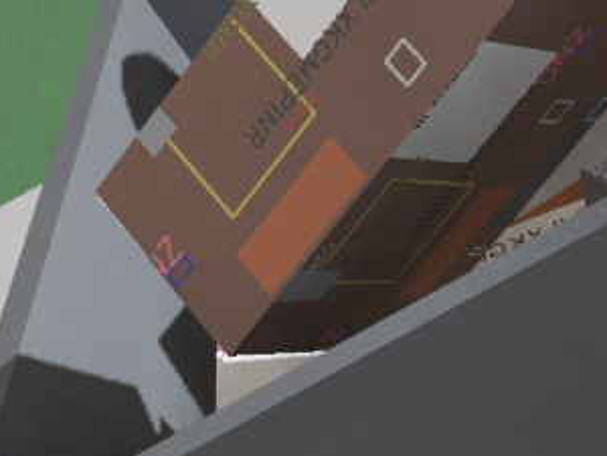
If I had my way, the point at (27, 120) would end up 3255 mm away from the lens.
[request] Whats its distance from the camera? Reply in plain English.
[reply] The depth is 3795 mm.
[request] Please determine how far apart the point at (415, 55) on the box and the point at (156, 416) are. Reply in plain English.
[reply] I get 192 mm.
